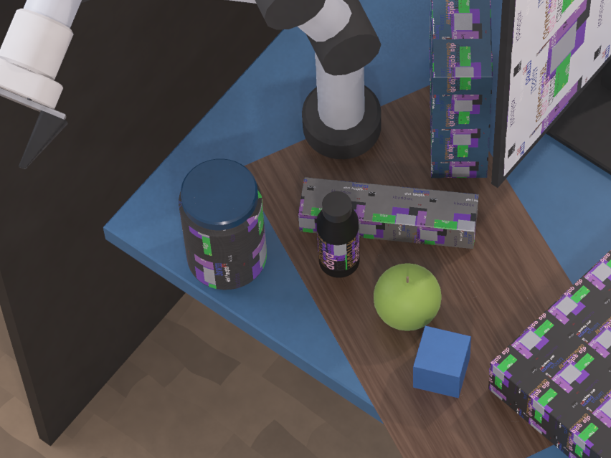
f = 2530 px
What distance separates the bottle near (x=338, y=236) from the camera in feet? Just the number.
8.5
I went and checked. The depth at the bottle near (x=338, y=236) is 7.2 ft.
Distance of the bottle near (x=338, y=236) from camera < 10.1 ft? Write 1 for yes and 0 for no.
1
